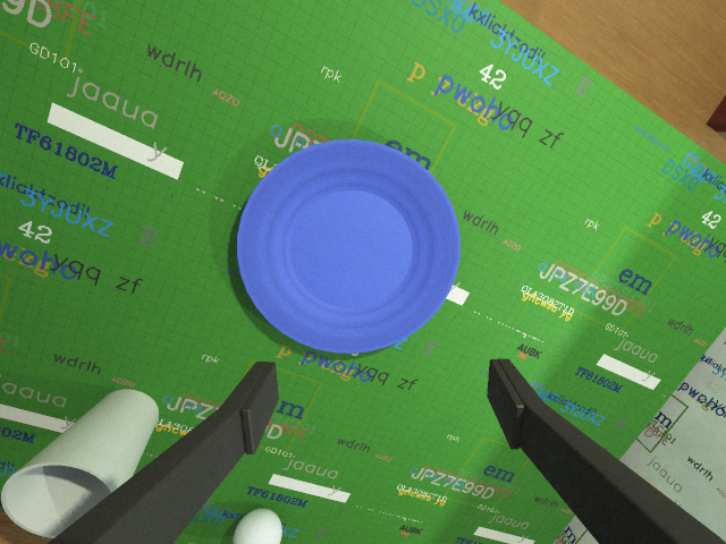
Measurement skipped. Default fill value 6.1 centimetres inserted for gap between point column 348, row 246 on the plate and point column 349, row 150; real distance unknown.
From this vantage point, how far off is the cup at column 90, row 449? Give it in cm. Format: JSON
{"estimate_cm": 33.7}
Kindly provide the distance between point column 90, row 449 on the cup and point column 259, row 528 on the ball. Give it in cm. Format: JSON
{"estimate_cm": 22}
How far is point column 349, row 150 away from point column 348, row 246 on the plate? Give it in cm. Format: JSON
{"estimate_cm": 9.5}
